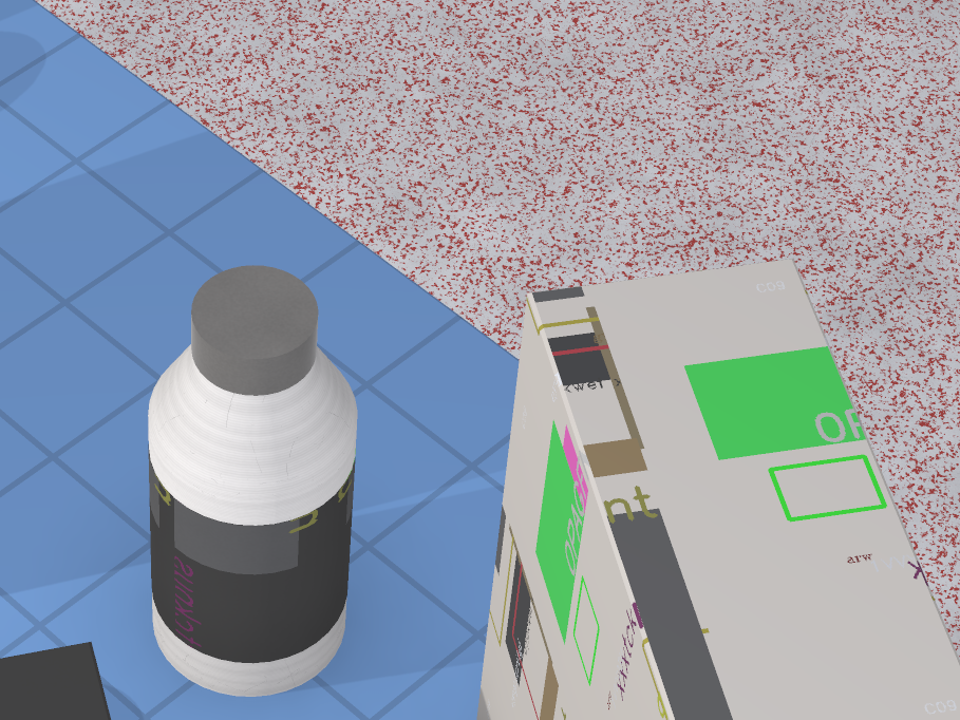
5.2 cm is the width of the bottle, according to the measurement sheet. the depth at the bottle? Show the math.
Real span = 5.2 cm (from the question)
Edge pixels: (149, 476), (353, 485)
Span in the image = sqrt((353 - 149)**2 + (485 - 476)**2) = 204 px
Focal length ~ 3050 px
Distance from the camera = focal length * real span / span in the image = 3050 * 5.2 / 204 = 77.7 cm
